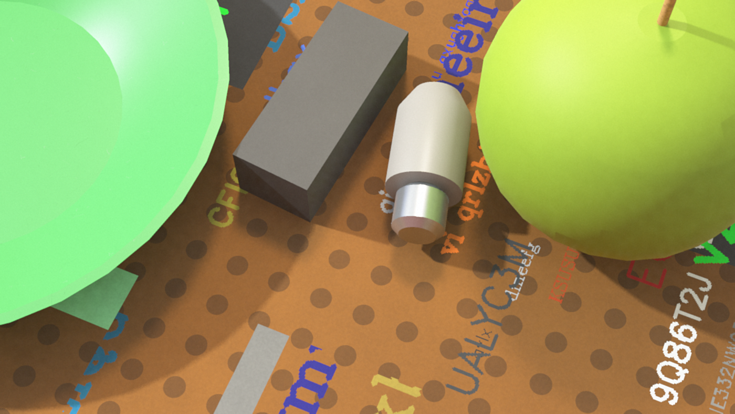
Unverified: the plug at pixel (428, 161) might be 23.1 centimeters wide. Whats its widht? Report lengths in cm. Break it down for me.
Distance from the camera ≈ 30.9 cm
Opposite edges: (389, 156), (465, 169)
Span in pixels = √((465 − 389)² + (169 − 156)²) = 77 px
Focal length ≈ 1120 px
True span = distance from the camera × span in pixels / focal length = 30.9 × 77 / 1120 = 2.1 cm
